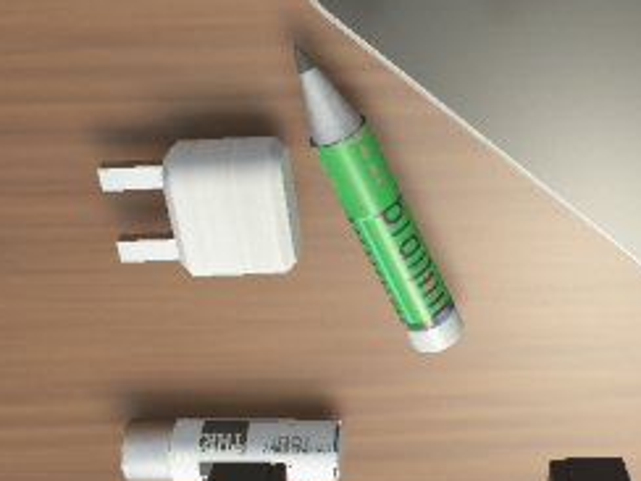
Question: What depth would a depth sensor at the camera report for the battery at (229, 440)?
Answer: 29 cm

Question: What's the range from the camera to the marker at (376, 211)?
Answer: 24 cm

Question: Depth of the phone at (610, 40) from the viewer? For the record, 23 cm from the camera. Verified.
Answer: 23 cm

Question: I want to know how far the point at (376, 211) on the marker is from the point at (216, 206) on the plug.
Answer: 4 cm

